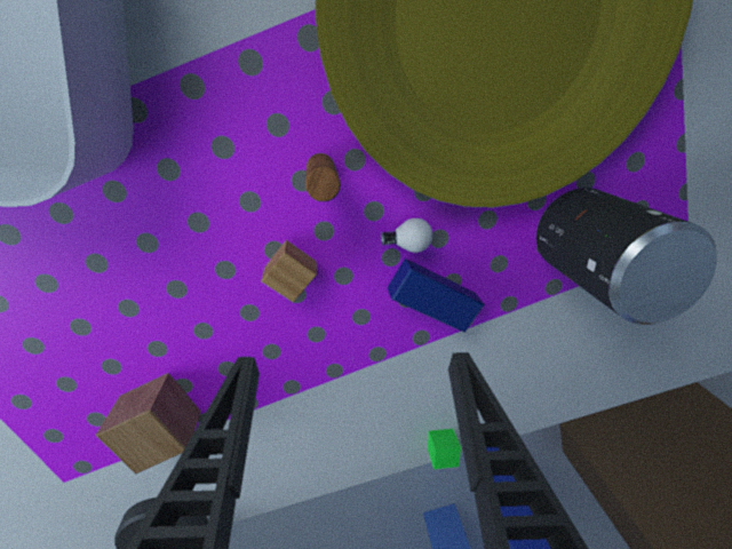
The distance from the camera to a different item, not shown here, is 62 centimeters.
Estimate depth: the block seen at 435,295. 36 centimeters
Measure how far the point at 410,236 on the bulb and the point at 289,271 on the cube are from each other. 9.8 centimeters
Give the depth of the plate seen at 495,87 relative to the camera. 32.1 centimeters
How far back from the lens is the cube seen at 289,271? 33.1 centimeters
